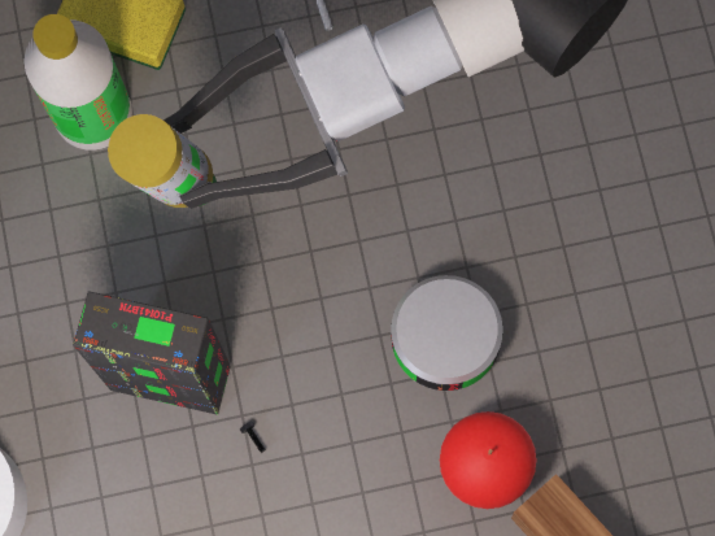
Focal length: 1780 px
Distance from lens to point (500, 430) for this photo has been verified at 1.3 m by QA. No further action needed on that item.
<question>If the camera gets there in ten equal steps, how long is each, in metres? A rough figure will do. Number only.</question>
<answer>0.13</answer>
